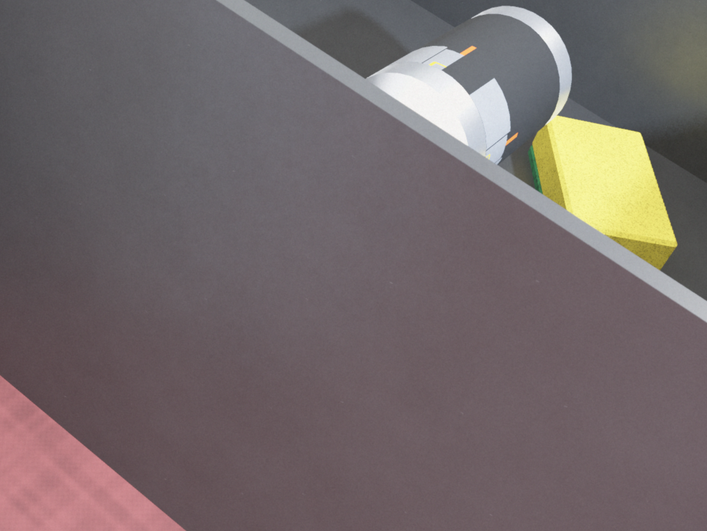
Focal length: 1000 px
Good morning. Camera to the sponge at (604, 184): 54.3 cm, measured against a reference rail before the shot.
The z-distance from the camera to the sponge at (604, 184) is 54.3 cm.
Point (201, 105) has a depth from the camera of 25.6 cm.
